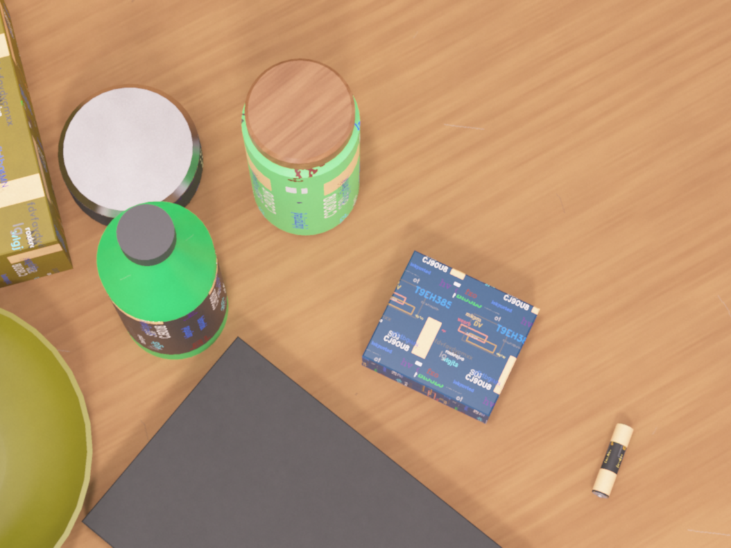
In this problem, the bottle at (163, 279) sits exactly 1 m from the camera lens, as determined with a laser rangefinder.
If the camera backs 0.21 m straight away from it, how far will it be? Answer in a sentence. That would be 1.21 m.
